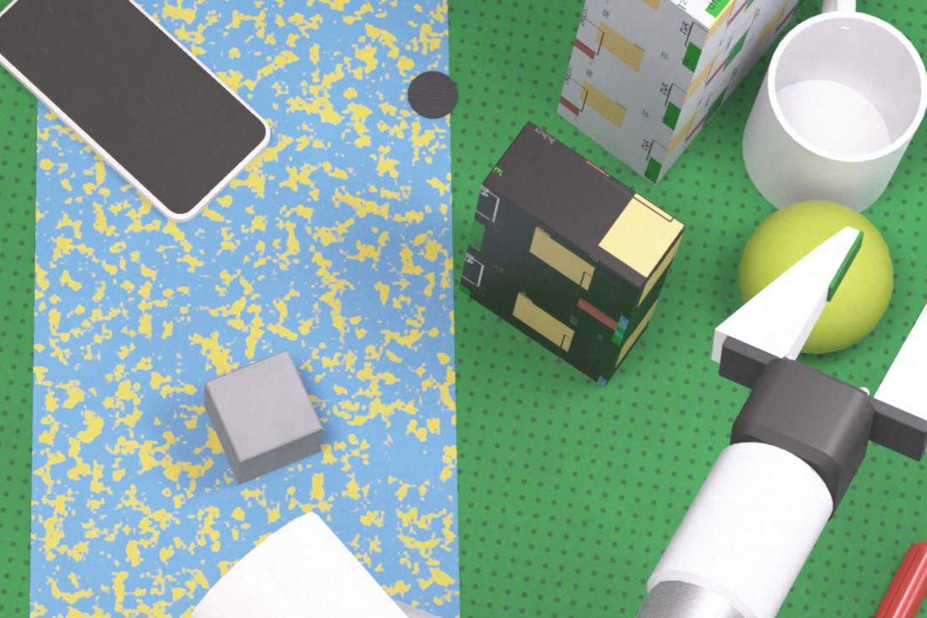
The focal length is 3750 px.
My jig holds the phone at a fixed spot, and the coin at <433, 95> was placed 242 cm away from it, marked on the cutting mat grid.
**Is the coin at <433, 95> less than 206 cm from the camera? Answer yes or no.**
No

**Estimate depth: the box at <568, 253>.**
220 cm

